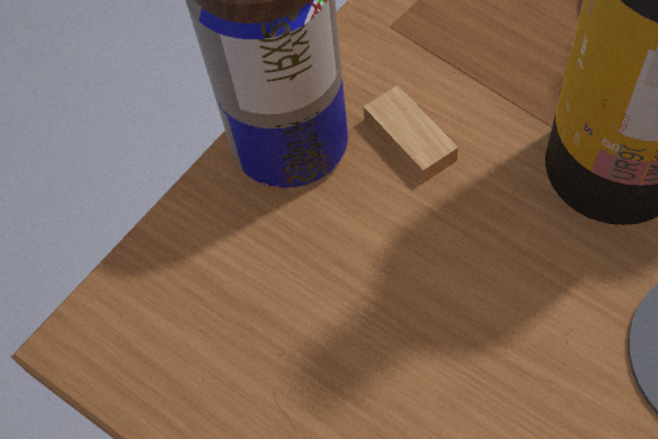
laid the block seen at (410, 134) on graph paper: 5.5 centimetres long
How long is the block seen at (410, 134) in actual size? 5.5 centimetres.
